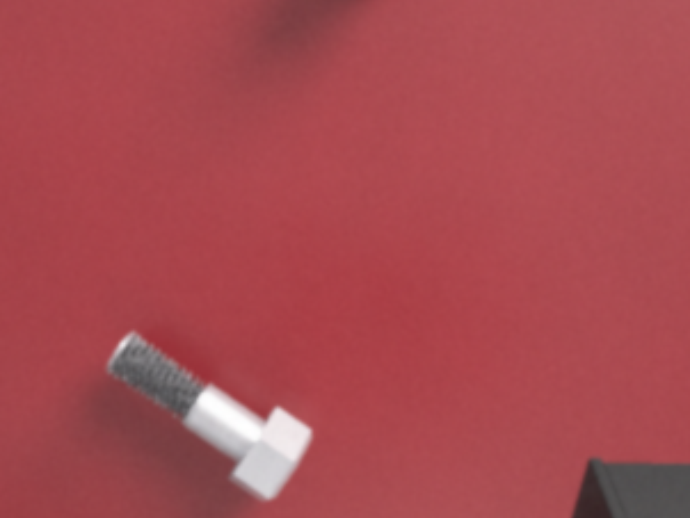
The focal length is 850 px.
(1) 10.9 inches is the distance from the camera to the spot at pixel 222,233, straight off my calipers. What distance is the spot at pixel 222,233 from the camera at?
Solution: 10.9 inches.
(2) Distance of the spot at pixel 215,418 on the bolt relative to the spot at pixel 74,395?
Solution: About 2.2 inches.
